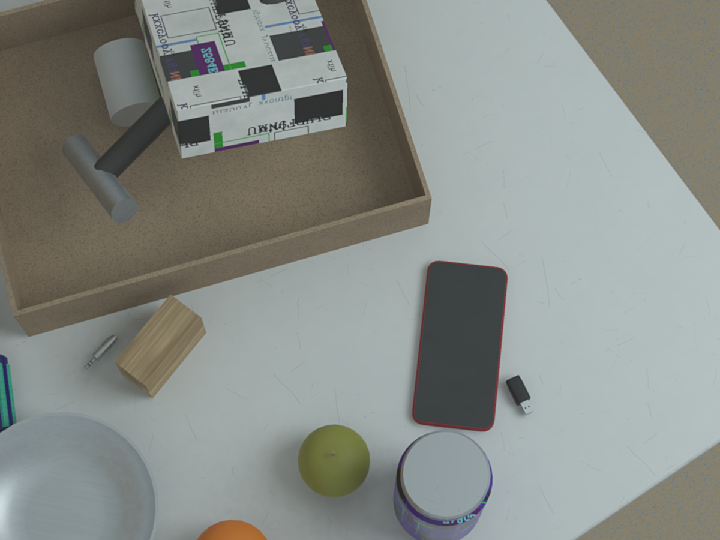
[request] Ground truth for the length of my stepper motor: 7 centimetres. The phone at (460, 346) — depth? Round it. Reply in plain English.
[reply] Looks like 162 centimetres.
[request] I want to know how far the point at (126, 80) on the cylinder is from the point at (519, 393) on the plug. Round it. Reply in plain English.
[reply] They're about 48 centimetres apart.
